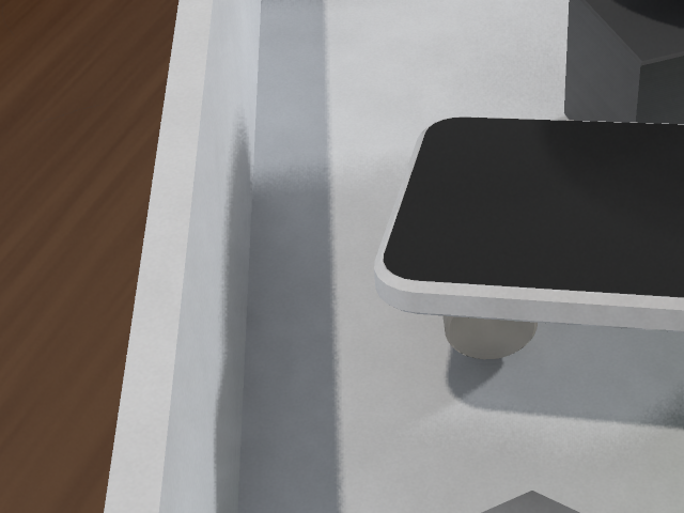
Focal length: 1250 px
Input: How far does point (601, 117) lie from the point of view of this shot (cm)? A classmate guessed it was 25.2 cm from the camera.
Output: ~35.1 cm
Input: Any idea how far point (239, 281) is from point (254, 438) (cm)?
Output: ~4.3 cm
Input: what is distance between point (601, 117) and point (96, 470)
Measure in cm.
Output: ~16.9 cm
